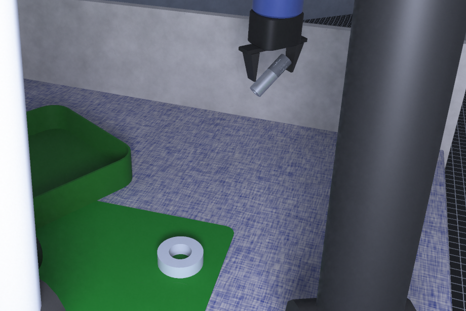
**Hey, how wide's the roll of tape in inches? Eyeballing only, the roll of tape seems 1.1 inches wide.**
Close to 2.5 inches.

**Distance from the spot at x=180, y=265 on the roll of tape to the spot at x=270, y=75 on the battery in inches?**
Roughly 11.9 inches in a straight line.

